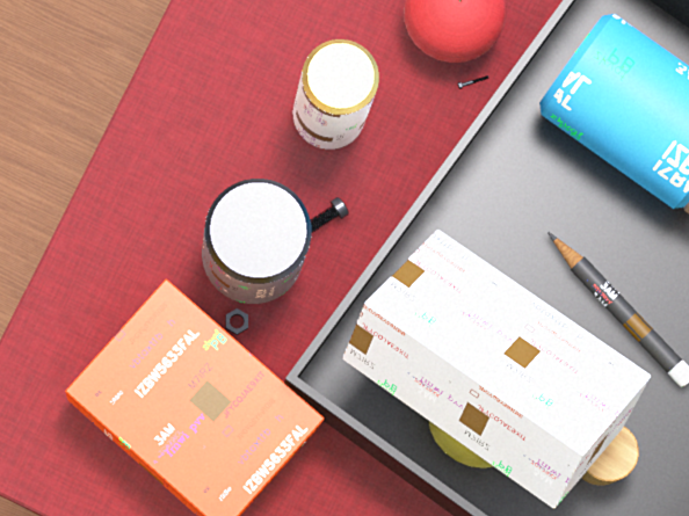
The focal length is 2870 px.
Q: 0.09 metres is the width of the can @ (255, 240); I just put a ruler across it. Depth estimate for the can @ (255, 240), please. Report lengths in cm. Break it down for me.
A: True size = 9.0 cm (given)
Endpoints: (205, 224), (304, 257)
Size in pixels = √((304 - 205)² + (257 - 224)²) = 104 px
Distance = focal length × true size / size in pixels = 2870 × 9.0 / 104 = 248.4 cm
